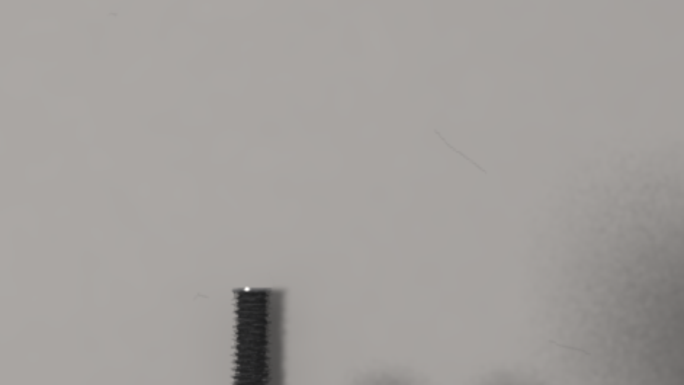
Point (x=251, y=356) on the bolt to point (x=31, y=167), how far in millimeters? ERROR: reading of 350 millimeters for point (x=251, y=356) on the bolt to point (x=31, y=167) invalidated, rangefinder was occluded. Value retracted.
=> ~65 millimeters
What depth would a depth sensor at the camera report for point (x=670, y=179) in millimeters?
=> ~143 millimeters
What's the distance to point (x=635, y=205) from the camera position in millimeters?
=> ~143 millimeters
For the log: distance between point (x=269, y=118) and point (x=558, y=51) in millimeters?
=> ~60 millimeters
